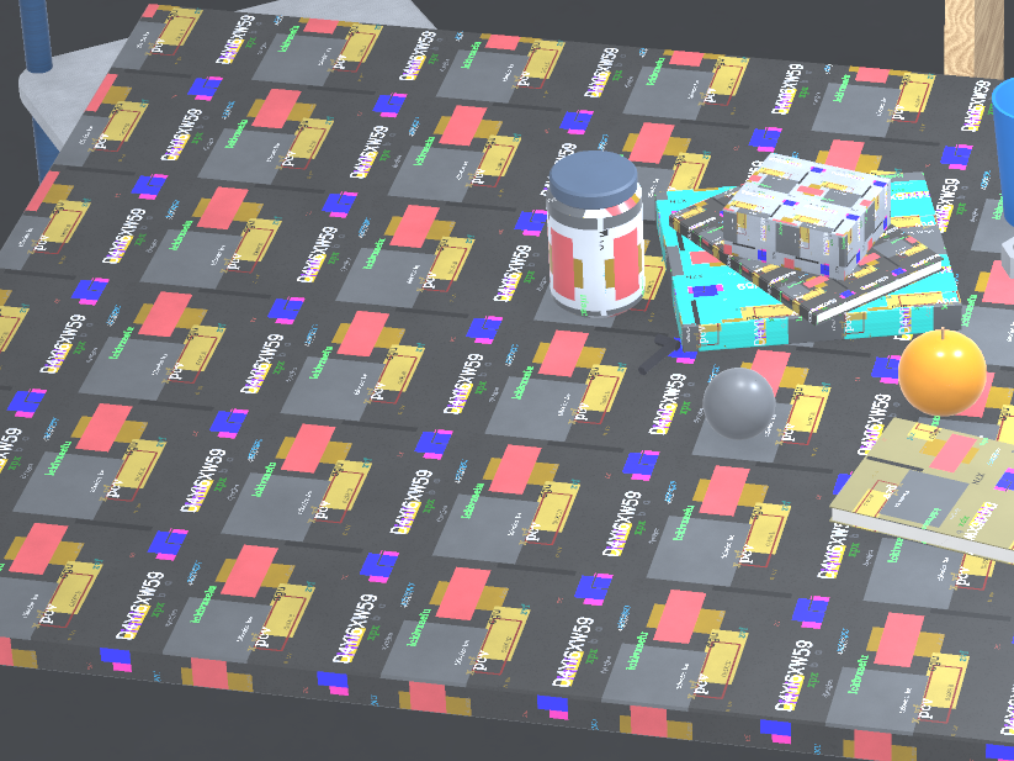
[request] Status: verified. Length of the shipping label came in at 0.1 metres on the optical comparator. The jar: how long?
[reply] roughly 0.13 metres
